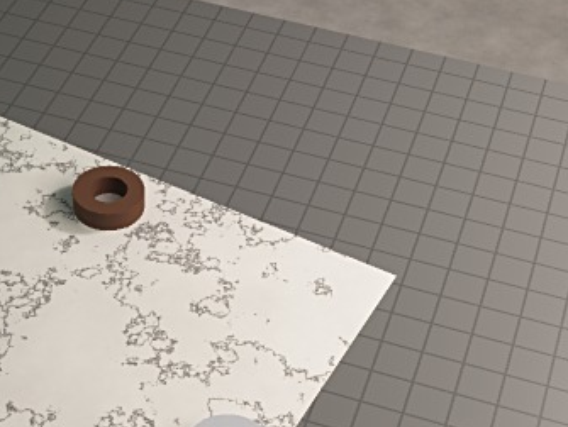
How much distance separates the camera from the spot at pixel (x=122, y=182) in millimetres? 1203
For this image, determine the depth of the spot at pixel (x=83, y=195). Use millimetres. 1185
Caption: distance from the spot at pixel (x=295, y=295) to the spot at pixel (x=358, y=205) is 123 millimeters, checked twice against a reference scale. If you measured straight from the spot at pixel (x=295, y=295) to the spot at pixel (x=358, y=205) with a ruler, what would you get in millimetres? 123
